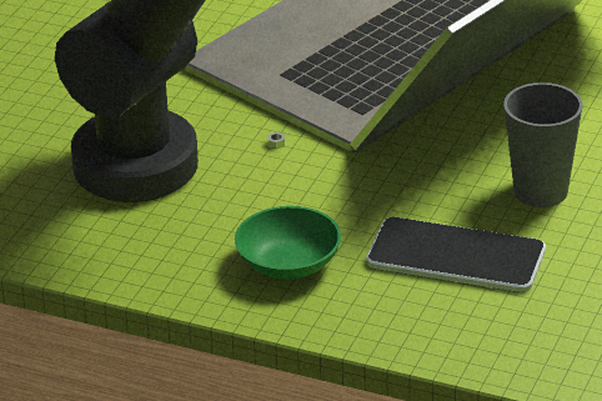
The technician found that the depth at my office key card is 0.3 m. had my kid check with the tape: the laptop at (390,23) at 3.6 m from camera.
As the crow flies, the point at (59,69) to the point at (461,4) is 0.7 m.
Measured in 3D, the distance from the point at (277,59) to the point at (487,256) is 0.5 m.
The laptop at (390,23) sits 3.6 m from the camera.
